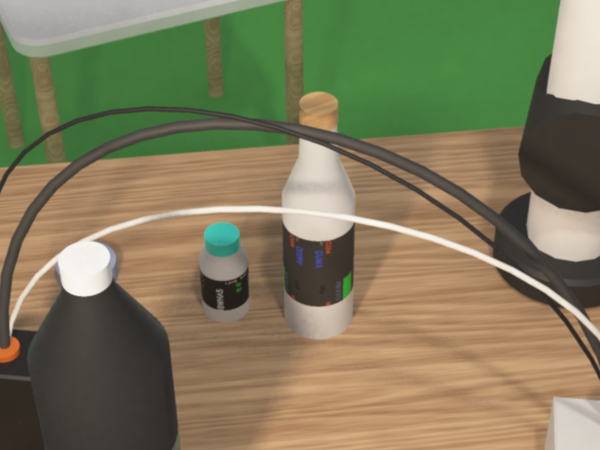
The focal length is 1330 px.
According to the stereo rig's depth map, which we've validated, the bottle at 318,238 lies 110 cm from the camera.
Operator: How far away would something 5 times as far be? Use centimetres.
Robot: 550 cm
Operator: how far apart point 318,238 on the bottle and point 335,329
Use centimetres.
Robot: approx. 11.3 cm
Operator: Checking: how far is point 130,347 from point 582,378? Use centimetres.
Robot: approx. 48 cm
